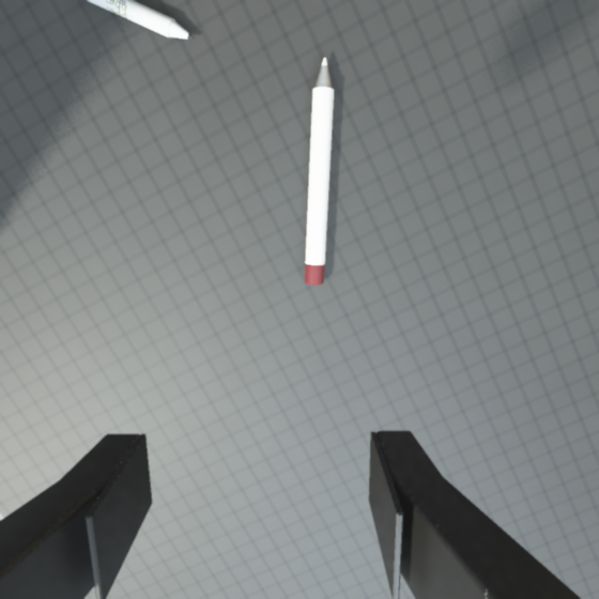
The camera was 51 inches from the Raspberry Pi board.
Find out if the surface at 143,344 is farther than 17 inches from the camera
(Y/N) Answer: N.
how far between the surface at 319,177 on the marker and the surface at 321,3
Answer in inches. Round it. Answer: ~4 inches
